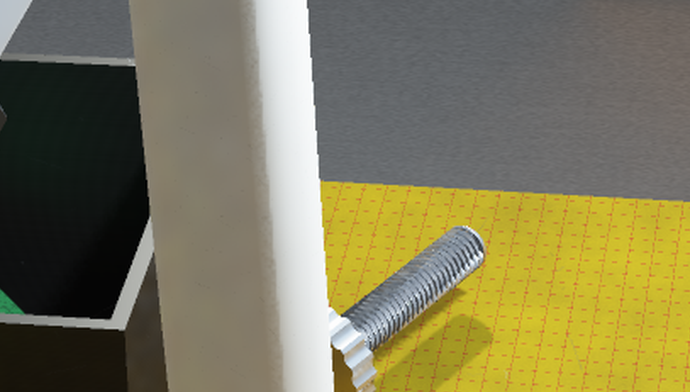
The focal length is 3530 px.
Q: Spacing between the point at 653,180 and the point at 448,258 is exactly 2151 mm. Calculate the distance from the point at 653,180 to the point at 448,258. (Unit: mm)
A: 2151 mm.
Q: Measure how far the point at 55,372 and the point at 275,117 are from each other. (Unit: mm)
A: 261 mm.
